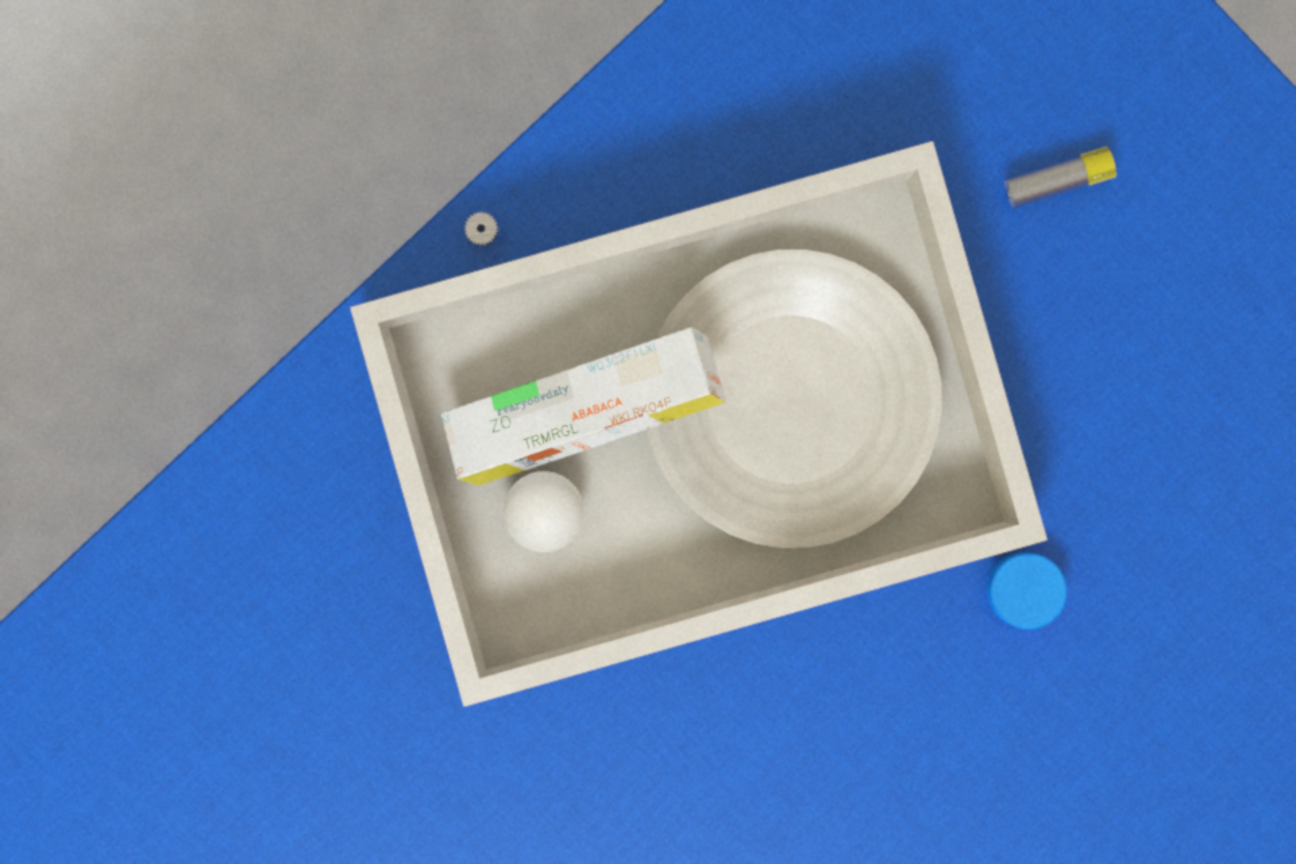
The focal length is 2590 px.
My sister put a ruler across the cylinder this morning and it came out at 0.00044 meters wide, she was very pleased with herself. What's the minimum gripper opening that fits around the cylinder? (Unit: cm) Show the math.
0.00044 meters can't be right, so I'll go by the picture.
Distance from the camera ≈ 167.7 cm
Edges: (987, 590), (1065, 590)
Apparent size = 1065 − 987 = 78 px
Real size = distance from the camera × apparent size / focal length = 167.7 × 78 / 2590 = 5.1 cm
